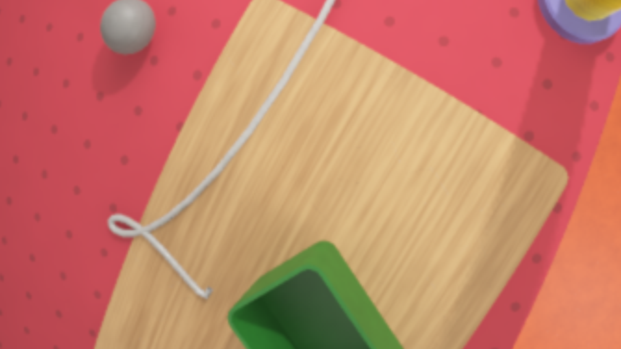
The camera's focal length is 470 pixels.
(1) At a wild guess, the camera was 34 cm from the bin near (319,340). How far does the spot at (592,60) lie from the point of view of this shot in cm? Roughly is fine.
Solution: 38 cm
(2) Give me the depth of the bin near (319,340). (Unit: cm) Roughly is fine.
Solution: 45 cm
